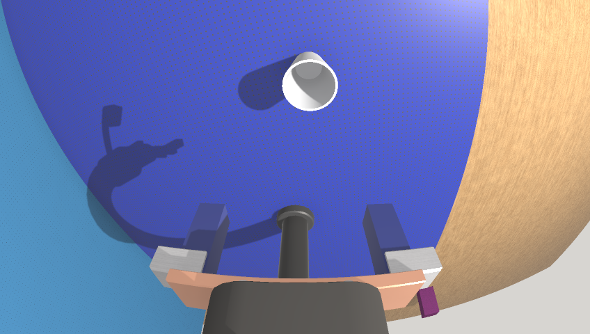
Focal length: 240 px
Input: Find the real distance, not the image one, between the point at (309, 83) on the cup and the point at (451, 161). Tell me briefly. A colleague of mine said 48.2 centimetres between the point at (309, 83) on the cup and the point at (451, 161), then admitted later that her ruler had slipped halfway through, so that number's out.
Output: roughly 36 centimetres
